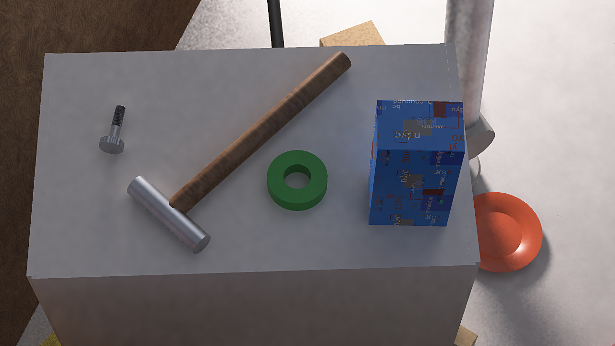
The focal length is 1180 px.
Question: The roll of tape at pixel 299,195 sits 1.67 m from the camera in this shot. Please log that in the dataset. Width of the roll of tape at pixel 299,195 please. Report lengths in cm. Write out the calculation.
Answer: Distance from the camera = 167.0 cm (from the question)
Endpoints: (267, 180), (327, 180)
Size in pixels = 327 - 267 = 60 px
Real size = distance from the camera × size in pixels / focal length = 167.0 × 60 / 1180 = 8.5 cm
